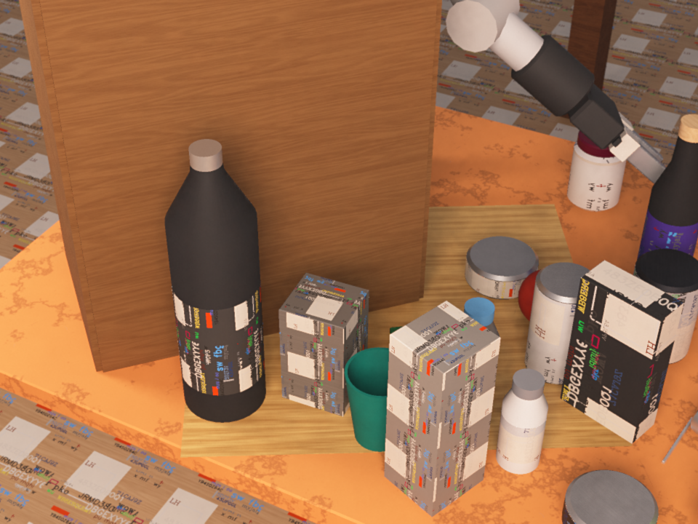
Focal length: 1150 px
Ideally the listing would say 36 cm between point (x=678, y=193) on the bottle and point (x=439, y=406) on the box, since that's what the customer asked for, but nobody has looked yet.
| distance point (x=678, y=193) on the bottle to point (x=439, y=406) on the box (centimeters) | 42 |
